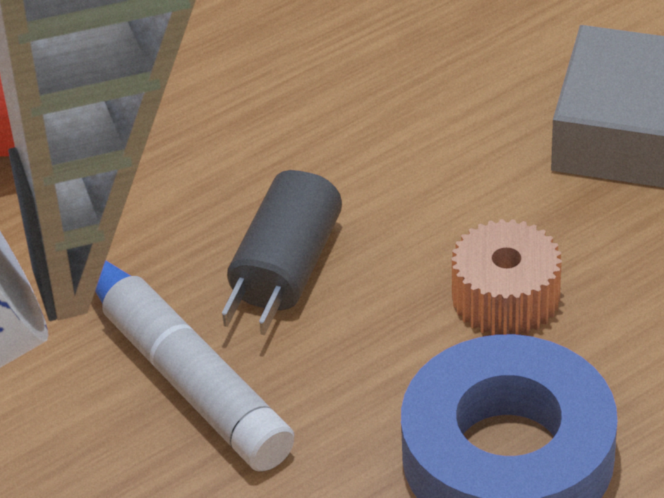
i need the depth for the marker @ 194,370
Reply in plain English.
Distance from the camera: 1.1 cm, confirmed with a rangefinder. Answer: 1.1 cm can't be right. It looks like about 70 cm.
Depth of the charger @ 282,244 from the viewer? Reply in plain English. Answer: It's 73 cm away.
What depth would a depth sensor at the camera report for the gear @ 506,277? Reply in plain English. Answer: It's roughly 72 cm from the lens.
